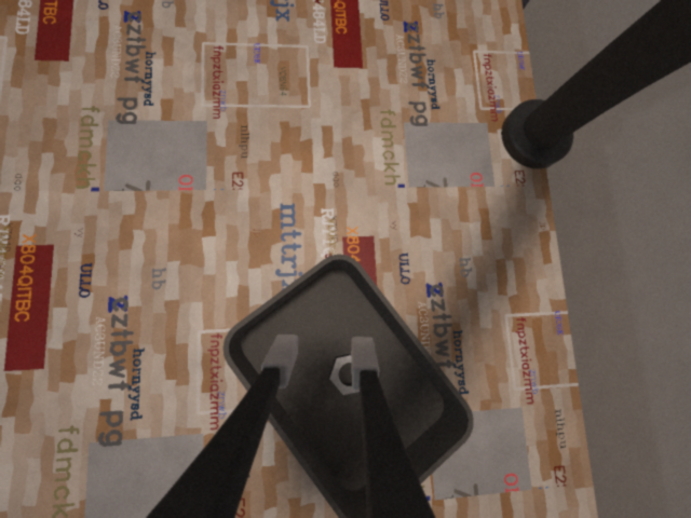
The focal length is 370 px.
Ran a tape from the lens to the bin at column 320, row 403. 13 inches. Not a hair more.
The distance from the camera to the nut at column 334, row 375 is 12.6 inches.
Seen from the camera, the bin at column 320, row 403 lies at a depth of 13 inches.
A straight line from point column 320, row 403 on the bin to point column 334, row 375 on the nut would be 1.3 inches long.
